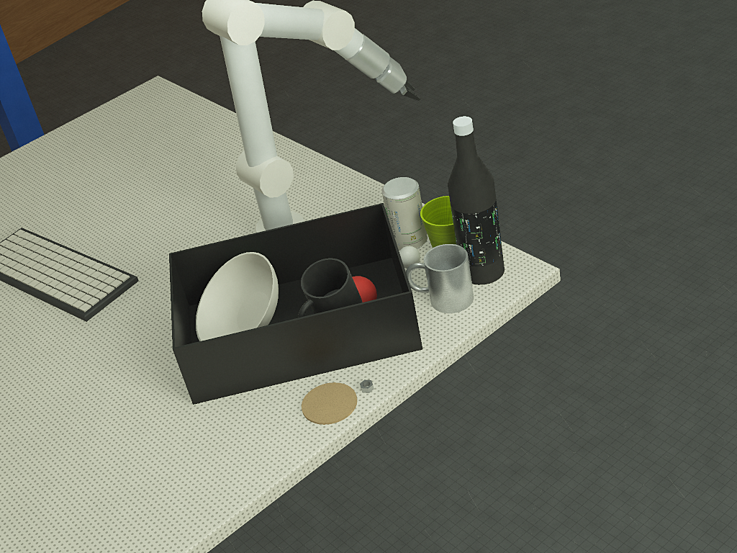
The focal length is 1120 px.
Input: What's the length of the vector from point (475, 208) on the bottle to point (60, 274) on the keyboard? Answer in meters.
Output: Around 0.82 metres.
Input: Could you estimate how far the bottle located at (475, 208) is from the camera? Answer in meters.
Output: Around 1.82 metres.
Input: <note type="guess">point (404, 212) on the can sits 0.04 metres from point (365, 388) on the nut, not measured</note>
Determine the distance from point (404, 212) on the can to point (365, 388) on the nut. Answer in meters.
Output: Around 0.37 metres.
